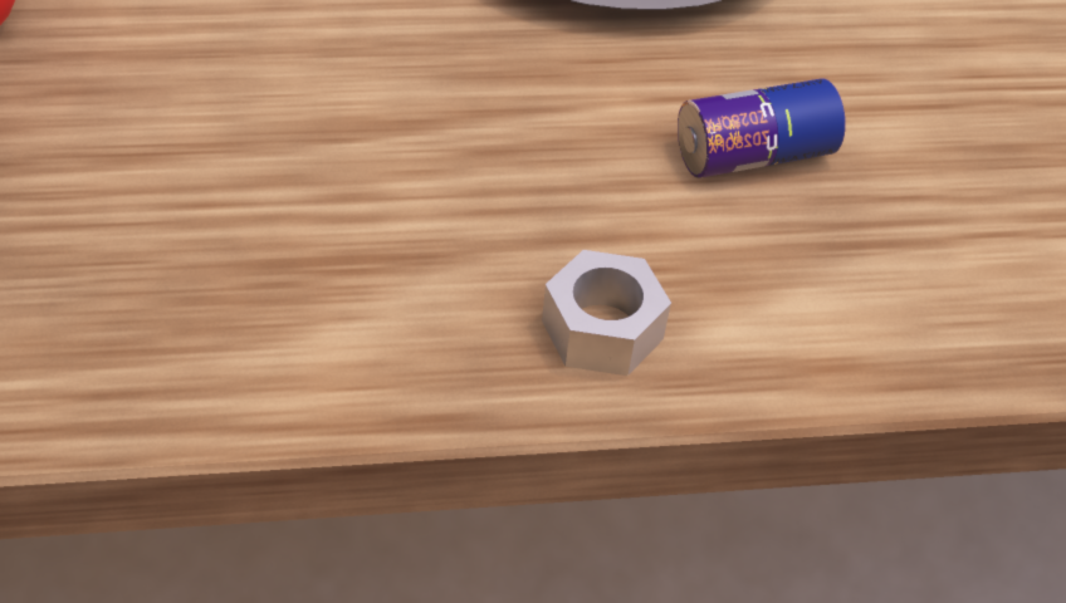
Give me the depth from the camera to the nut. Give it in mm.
400
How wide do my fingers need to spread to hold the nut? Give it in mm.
36
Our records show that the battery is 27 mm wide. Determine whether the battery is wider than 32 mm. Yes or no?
no
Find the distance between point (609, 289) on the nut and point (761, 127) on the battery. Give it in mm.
88
